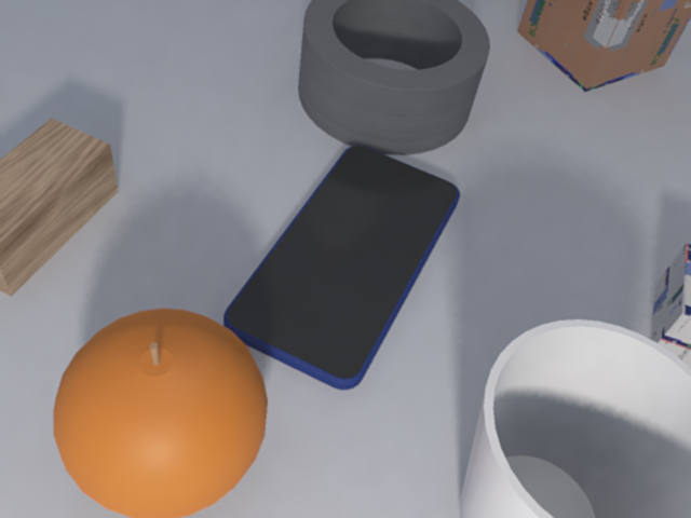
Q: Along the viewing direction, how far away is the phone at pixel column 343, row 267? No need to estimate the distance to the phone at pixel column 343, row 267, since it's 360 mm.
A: 360 mm
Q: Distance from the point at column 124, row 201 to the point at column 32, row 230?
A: About 59 mm
